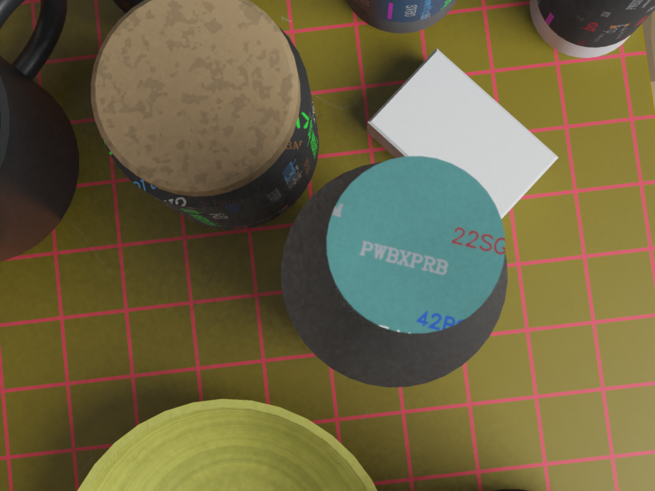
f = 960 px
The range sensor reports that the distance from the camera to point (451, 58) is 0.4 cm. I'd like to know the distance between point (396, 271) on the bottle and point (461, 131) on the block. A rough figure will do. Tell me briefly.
Roughly 0.22 m in a straight line.
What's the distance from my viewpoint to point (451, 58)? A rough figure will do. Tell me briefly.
0.4 cm can't be right. It looks like about 0.4 m.
